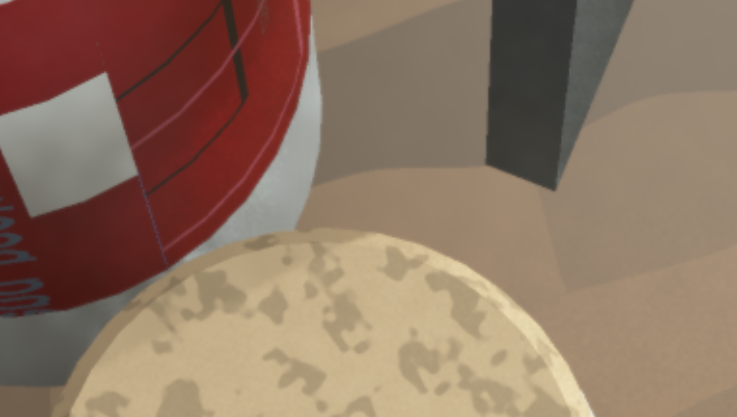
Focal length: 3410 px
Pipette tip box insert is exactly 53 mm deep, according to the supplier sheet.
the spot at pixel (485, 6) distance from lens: 472 mm
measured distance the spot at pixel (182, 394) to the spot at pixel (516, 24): 52 mm
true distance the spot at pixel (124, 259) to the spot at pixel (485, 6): 85 mm
